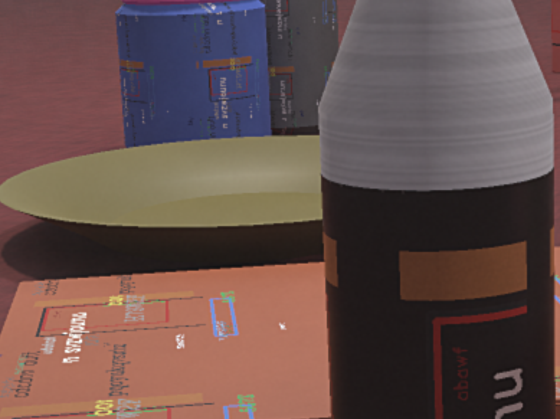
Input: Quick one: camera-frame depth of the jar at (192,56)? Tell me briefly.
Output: Somewhere near 0.822 meters.
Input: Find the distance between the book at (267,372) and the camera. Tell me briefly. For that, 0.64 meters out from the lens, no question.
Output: It's 0.64 meters away.
